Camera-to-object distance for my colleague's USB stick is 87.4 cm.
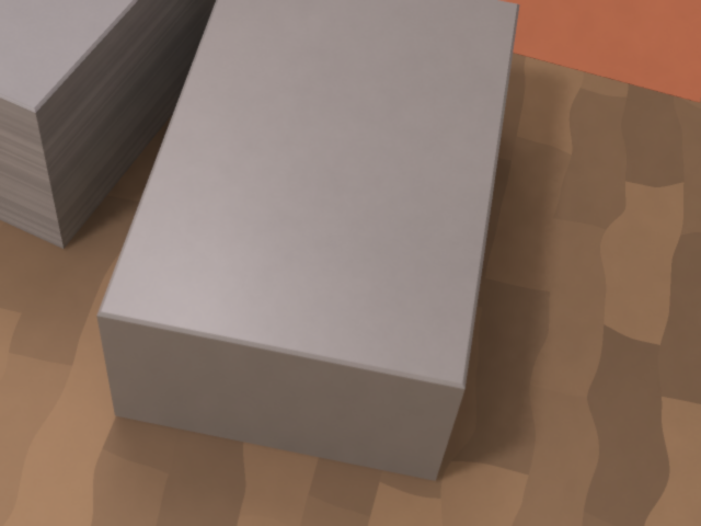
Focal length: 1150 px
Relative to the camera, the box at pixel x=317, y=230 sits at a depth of 28.1 cm.
